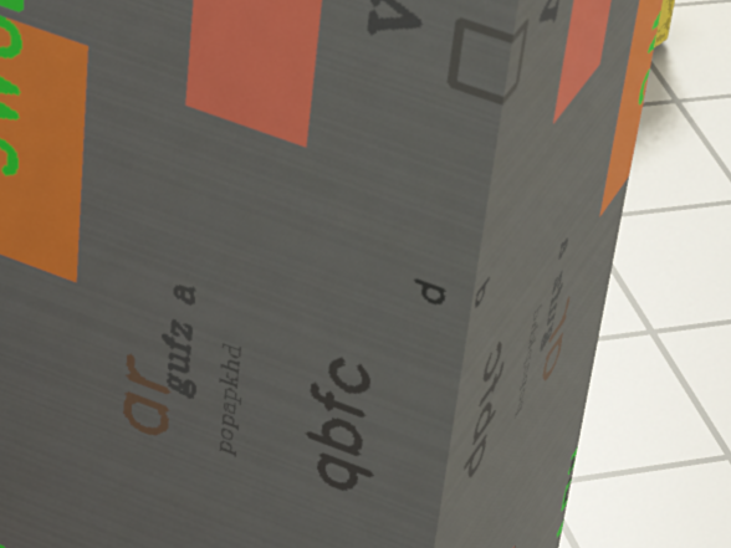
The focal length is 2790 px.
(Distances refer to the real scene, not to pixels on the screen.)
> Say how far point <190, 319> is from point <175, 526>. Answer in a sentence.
I'd say 37 mm.
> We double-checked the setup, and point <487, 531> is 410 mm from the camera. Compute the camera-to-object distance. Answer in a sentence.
The answer is 410 mm.
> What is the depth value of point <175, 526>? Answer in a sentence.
It's 402 mm away.
